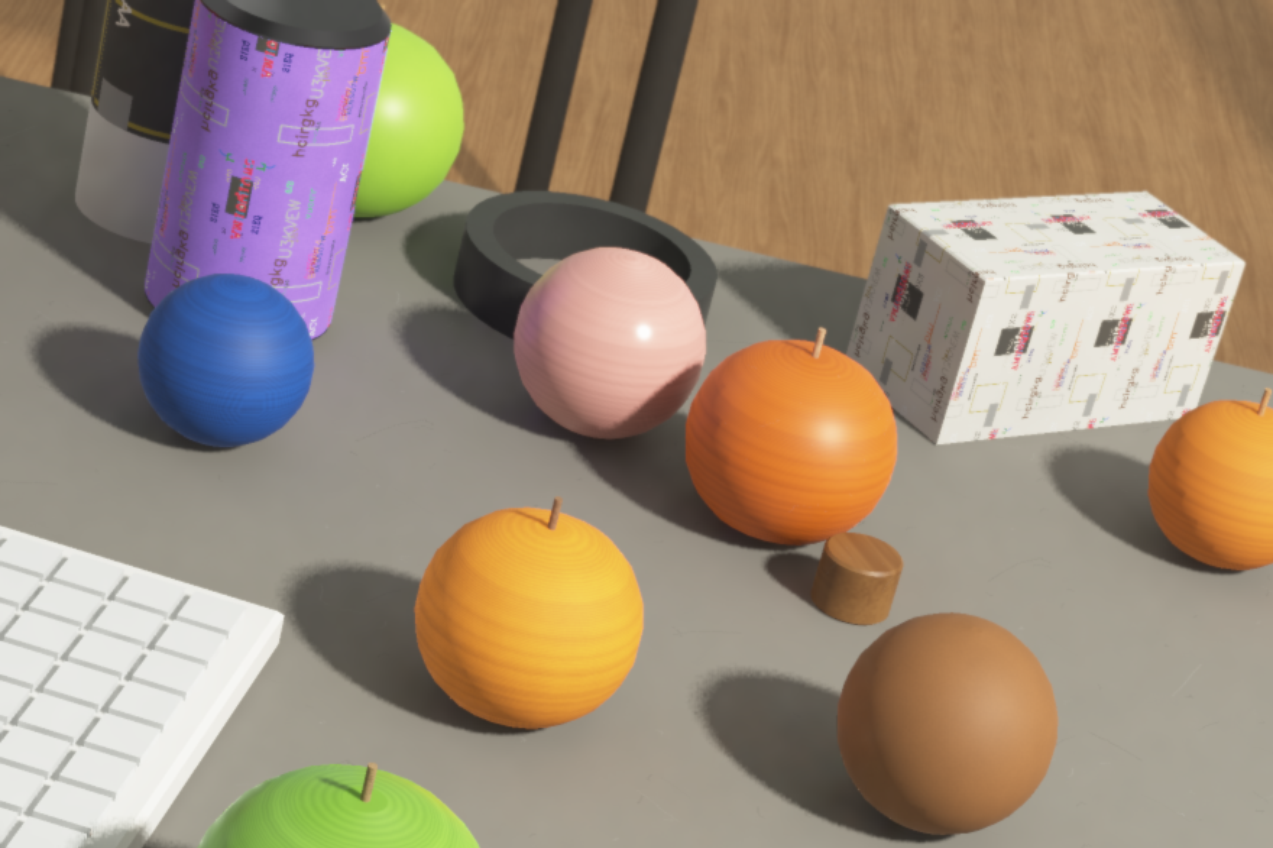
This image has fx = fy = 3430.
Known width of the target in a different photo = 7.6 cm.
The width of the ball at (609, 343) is 6.5 cm.
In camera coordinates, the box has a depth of 127.4 cm.
